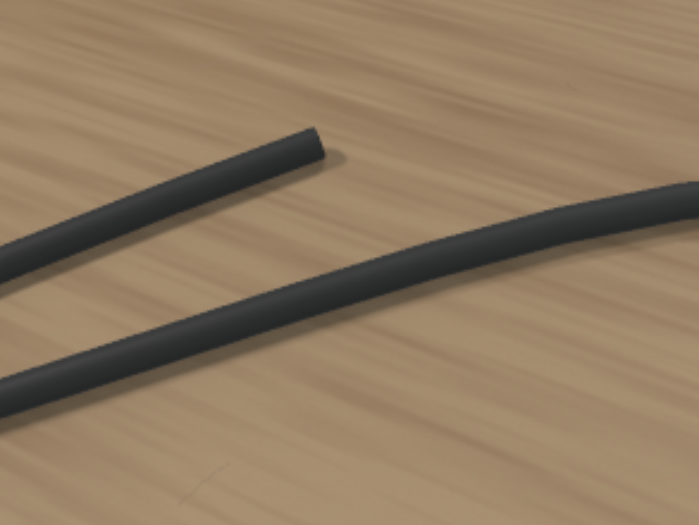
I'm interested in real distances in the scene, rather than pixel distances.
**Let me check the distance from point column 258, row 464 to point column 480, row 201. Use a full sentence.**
A straight line from point column 258, row 464 to point column 480, row 201 would be 60 mm long.

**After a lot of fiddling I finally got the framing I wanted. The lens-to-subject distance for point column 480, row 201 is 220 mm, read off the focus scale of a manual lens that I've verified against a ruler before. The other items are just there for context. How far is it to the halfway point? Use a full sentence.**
It works out to 110 mm.

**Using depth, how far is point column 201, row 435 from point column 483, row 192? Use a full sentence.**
Measured point to point, point column 201, row 435 and point column 483, row 192 are 61 mm apart.

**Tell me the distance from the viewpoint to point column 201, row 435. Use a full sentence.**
The z-distance from the camera to point column 201, row 435 is 196 mm.

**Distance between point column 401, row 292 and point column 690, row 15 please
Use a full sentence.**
Measured in 3D, the distance from point column 401, row 292 to point column 690, row 15 is 81 mm.

